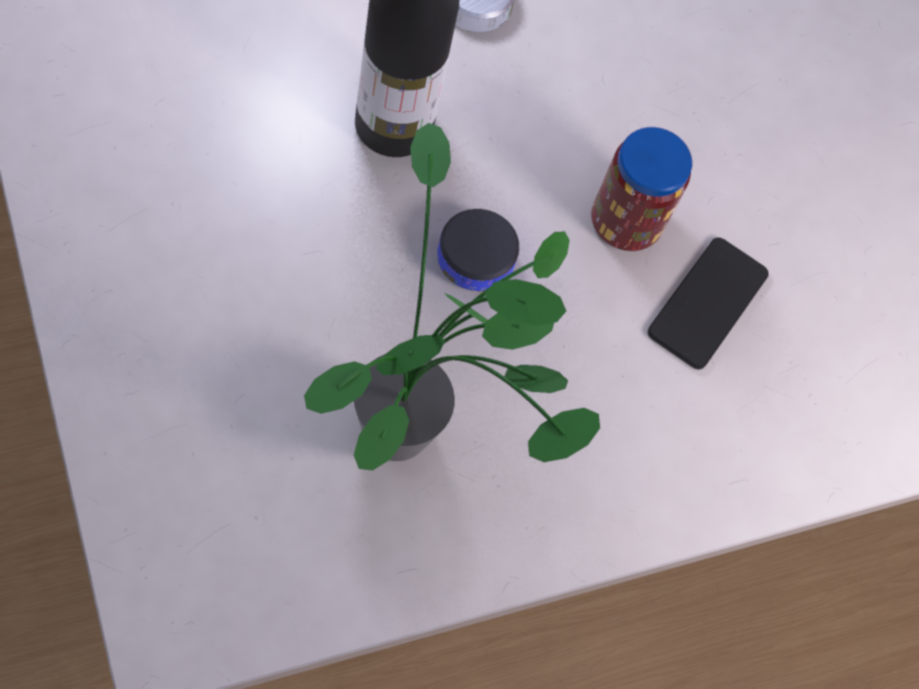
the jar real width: 8 centimetres
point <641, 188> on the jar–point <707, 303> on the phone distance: 17 centimetres
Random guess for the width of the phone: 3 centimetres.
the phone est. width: 7 centimetres
